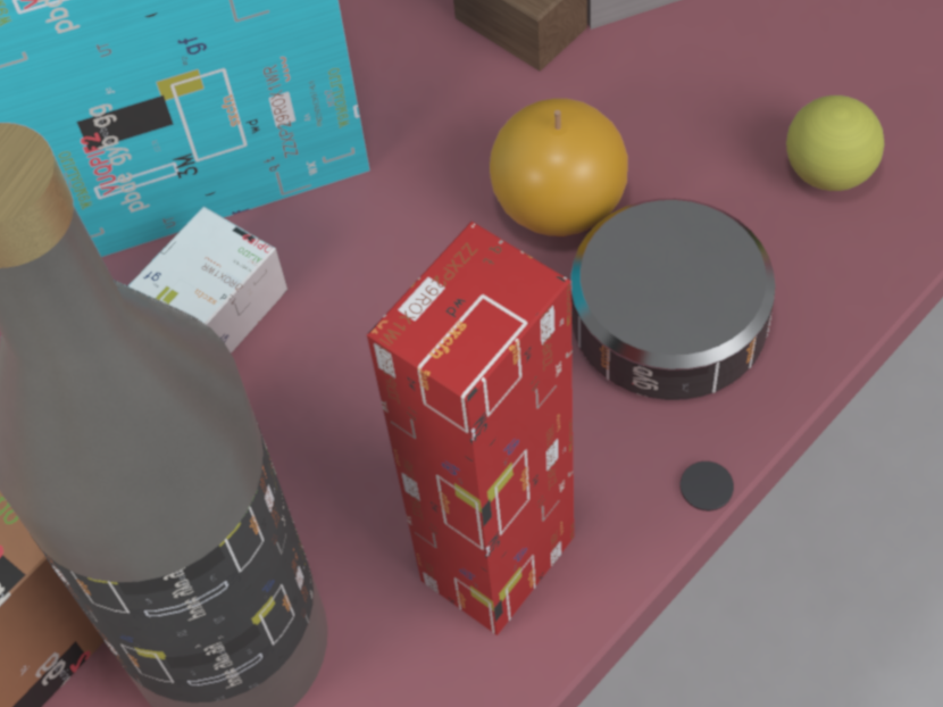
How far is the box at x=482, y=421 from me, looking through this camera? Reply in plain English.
Depth: 47.4 cm.

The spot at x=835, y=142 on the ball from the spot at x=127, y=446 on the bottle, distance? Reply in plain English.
That's roughly 37.3 cm.

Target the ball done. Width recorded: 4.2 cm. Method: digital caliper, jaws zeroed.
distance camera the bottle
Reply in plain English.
43.2 cm.

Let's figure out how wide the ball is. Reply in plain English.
4.2 cm

